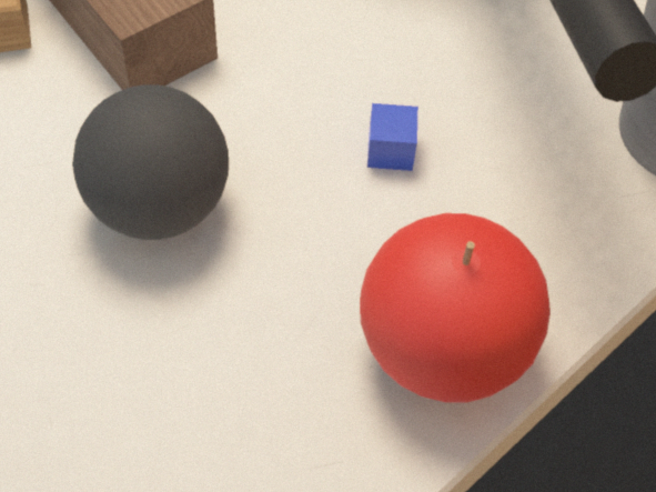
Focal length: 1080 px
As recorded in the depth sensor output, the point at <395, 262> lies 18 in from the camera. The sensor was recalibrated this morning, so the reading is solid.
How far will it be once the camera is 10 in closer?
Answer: 8 in.
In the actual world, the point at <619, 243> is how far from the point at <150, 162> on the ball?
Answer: 9.4 in.
